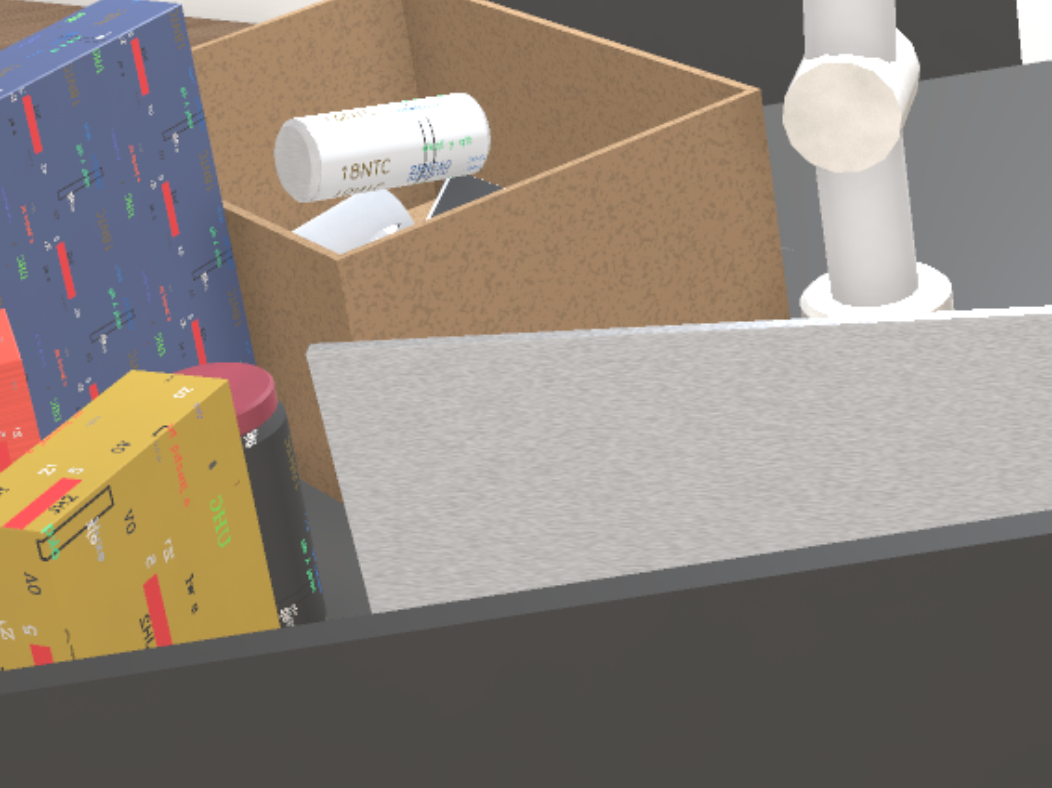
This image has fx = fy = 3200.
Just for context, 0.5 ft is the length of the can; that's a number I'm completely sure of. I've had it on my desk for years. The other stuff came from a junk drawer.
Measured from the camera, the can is 7.2 ft away.
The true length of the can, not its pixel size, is 0.5 ft.
